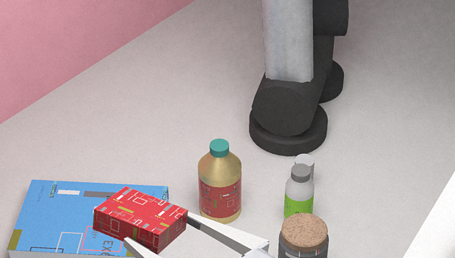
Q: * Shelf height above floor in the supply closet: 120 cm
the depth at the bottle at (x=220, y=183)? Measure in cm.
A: That's 132.5cm.
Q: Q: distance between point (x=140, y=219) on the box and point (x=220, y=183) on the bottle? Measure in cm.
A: Roughly 35.9cm in a straight line.
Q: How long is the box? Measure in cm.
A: Somewhere around 9.7cm.
